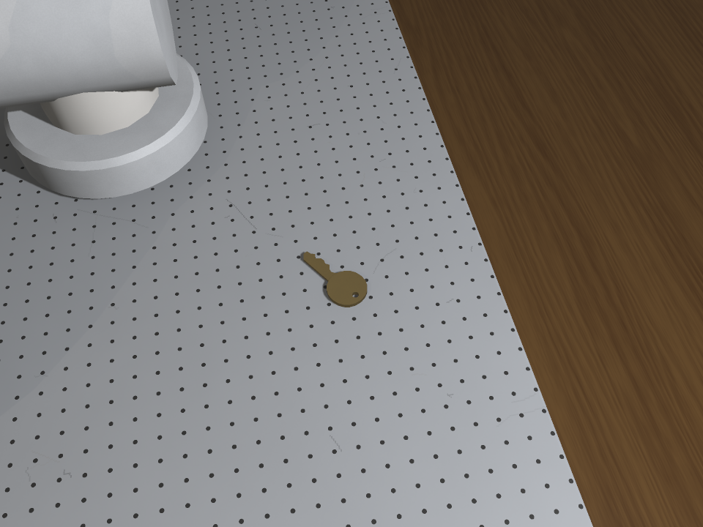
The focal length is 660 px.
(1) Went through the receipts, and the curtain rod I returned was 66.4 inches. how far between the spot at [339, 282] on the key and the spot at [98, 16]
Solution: around 7.9 inches
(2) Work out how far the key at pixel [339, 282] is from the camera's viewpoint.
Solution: around 15.9 inches
